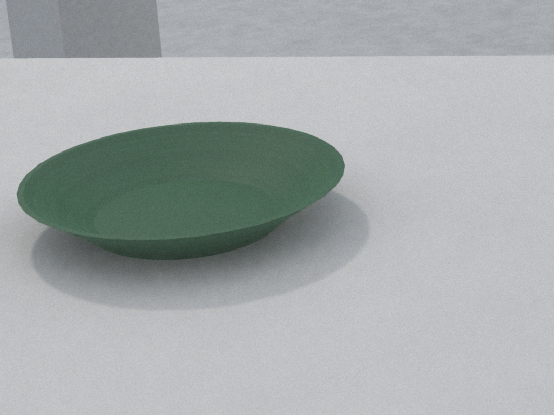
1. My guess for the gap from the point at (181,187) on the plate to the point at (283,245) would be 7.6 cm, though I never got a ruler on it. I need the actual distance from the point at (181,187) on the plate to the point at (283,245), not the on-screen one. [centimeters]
The Euclidean distance from the point at (181,187) on the plate to the point at (283,245) measures 8.8 cm.
